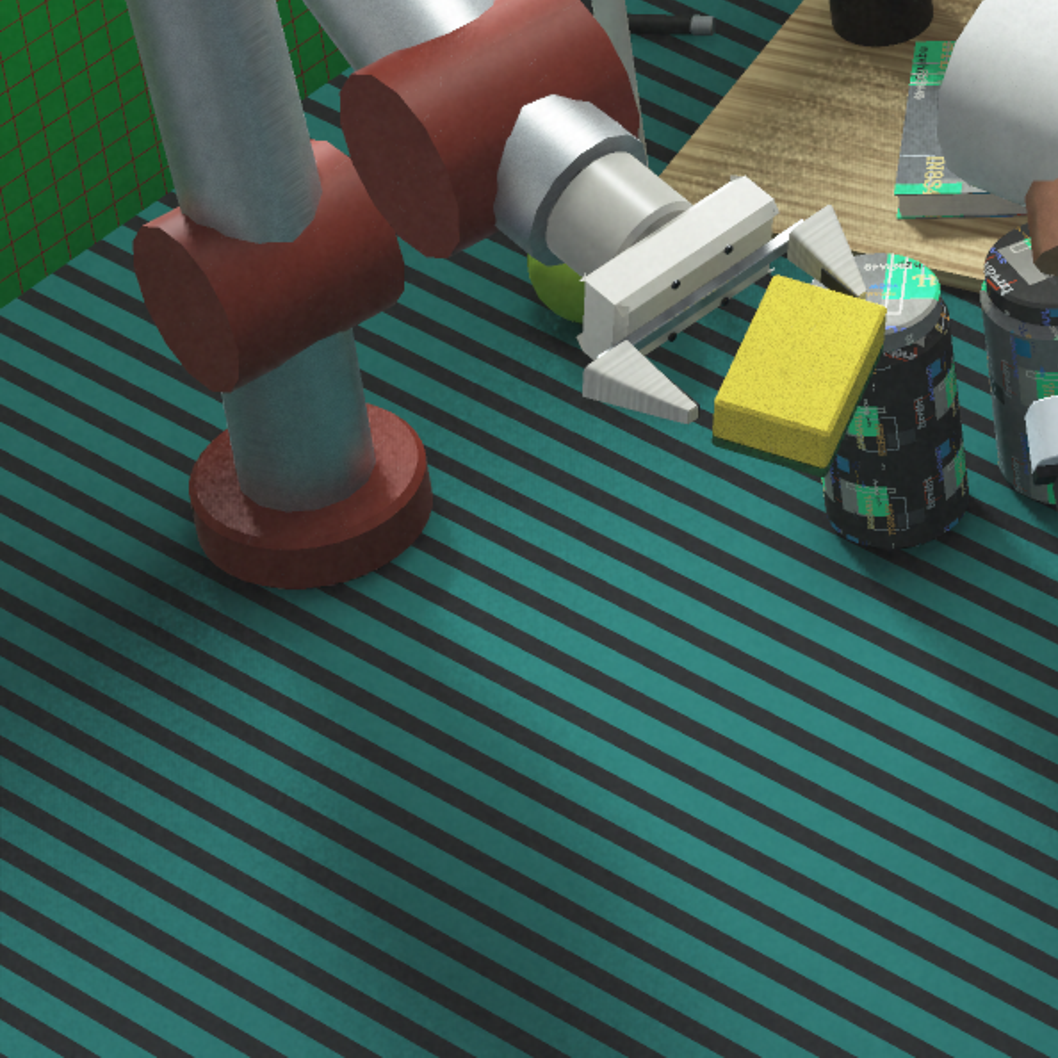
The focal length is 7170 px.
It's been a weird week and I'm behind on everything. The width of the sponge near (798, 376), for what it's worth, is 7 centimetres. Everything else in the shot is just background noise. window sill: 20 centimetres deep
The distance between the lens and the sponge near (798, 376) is 380 centimetres.
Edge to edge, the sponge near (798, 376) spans 7 centimetres.
